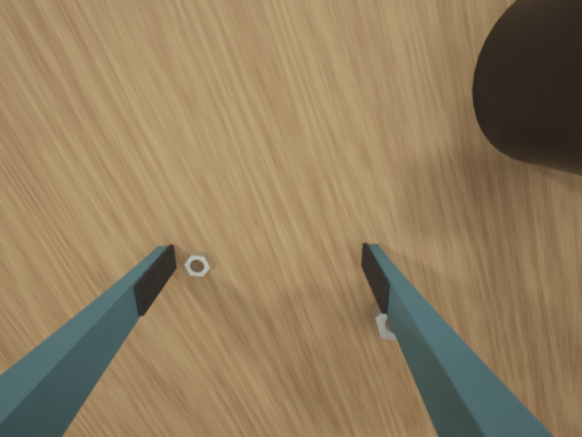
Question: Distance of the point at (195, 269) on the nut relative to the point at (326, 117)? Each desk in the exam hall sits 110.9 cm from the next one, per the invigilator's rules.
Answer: They're about 8.6 cm apart.

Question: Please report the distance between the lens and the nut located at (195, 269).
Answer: 15 cm, roughly.

